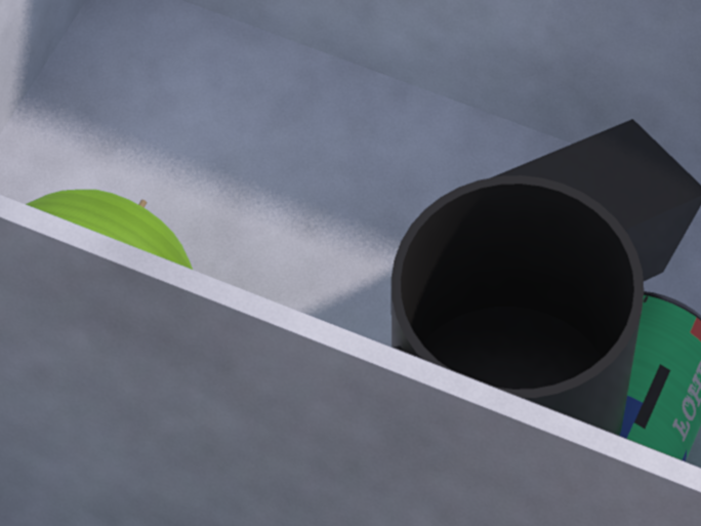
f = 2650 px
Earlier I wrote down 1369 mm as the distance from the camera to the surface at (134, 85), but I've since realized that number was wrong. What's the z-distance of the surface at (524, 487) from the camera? 757 mm
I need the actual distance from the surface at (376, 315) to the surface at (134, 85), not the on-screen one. 144 mm
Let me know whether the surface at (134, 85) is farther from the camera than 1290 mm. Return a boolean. False
